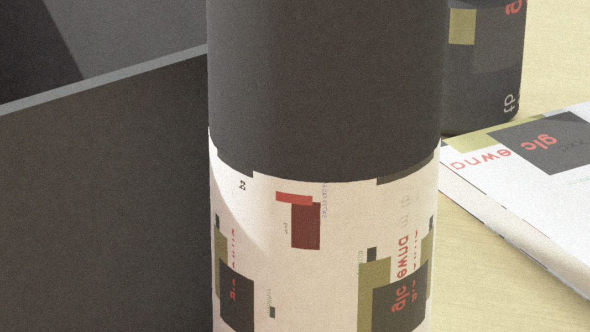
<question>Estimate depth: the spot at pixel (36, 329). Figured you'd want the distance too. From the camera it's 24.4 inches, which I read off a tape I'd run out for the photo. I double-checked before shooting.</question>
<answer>24.4 inches</answer>
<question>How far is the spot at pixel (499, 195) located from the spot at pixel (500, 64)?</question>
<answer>About 4.5 inches</answer>
